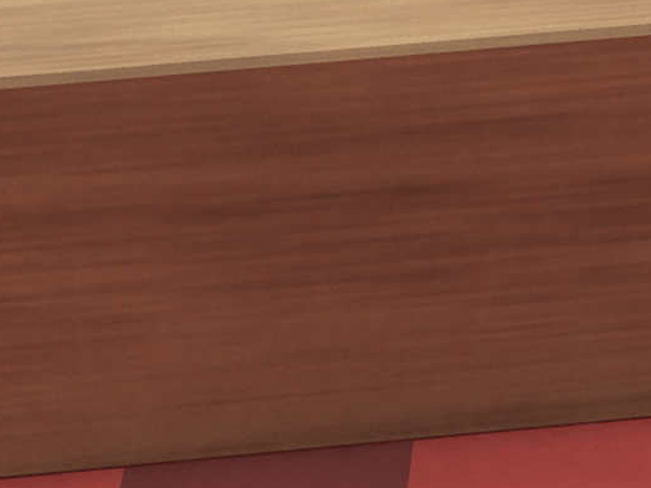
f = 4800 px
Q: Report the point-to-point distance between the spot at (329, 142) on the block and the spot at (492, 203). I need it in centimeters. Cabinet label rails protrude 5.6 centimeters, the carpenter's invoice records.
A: 2.1
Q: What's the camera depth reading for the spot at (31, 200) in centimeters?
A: 53.9
